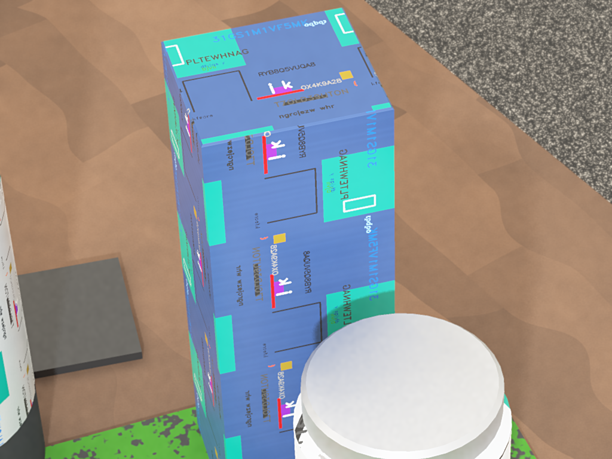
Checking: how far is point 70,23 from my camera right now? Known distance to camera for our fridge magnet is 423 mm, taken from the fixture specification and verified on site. around 1173 mm
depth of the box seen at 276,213 around 778 mm
